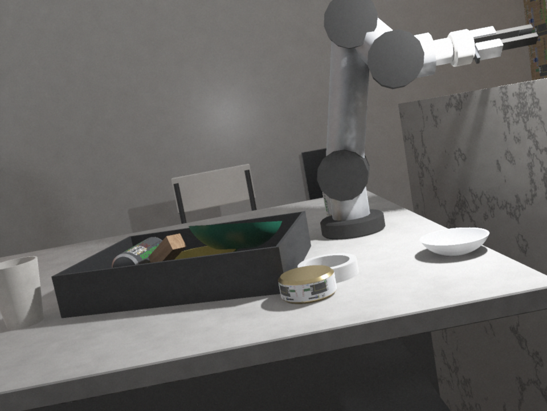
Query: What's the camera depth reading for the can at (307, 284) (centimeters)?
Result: 78.8 cm
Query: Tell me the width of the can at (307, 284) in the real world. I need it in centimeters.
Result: 8.2 cm
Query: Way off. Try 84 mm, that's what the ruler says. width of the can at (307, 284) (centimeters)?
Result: 8.4 cm
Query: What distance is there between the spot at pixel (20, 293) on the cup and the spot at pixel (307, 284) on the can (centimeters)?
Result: 50.3 cm
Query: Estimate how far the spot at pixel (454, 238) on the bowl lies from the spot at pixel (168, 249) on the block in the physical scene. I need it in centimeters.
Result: 51 cm
